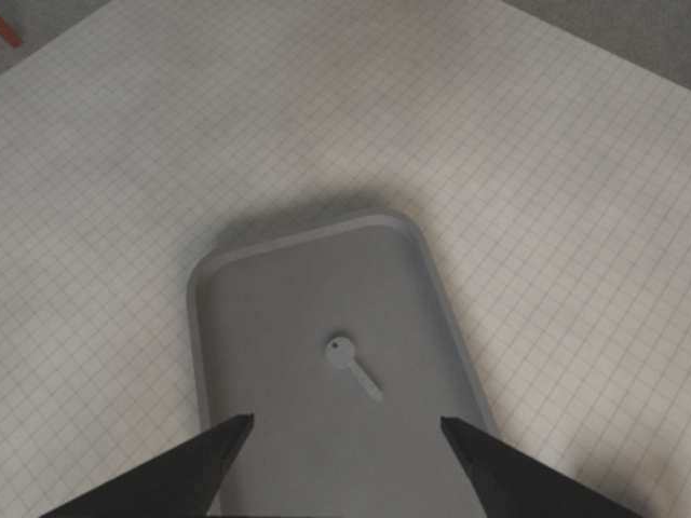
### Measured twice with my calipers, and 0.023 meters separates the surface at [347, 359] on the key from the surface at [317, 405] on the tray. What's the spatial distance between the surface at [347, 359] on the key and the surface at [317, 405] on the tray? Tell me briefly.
I get 0.023 meters.

